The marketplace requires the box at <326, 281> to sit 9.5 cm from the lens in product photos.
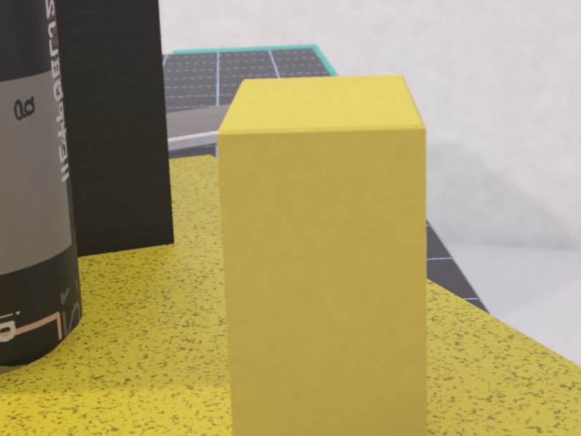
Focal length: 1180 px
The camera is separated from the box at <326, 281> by 25.7 cm.
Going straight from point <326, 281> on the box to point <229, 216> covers 2.5 cm.
